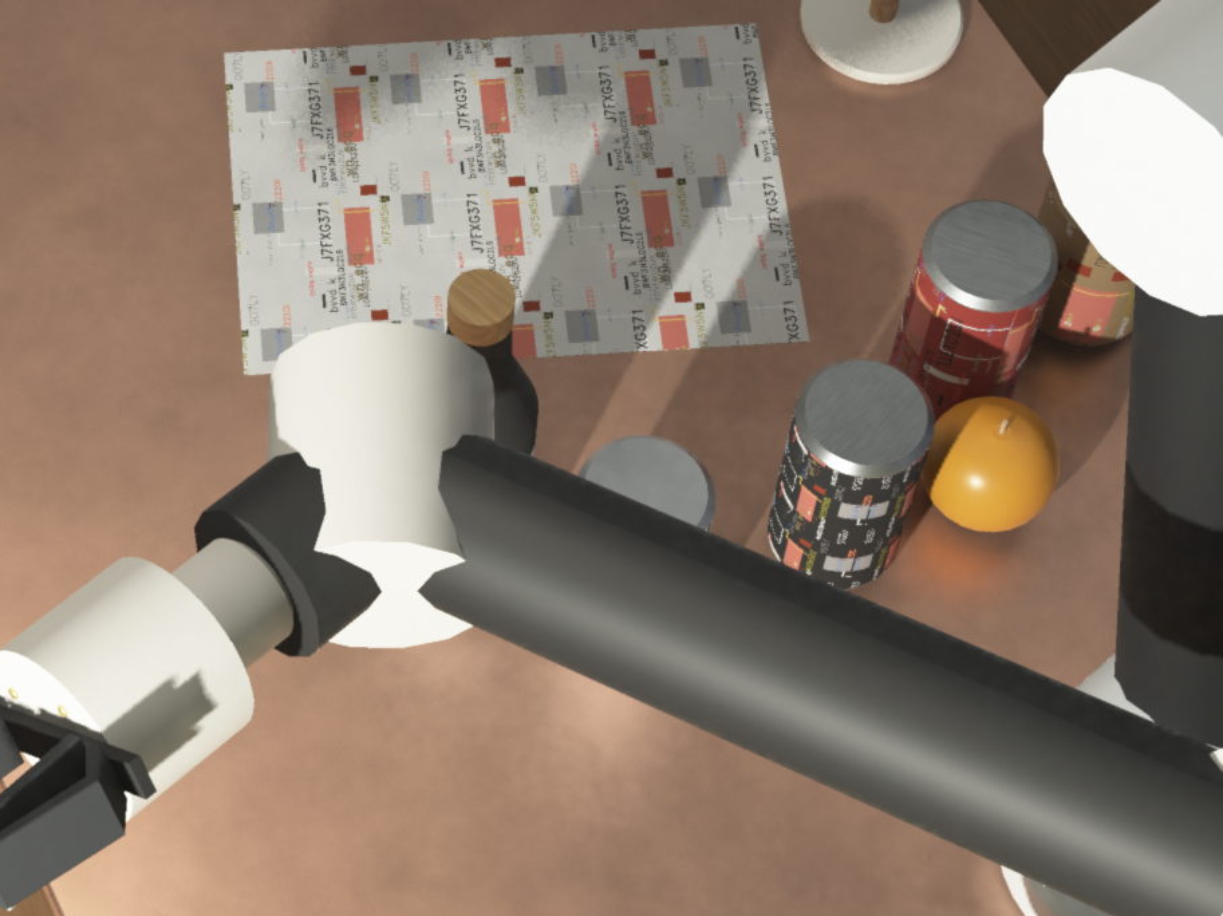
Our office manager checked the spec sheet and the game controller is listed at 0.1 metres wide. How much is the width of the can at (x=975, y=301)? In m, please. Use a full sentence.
The can at (x=975, y=301) has a width of 0.06 metres.

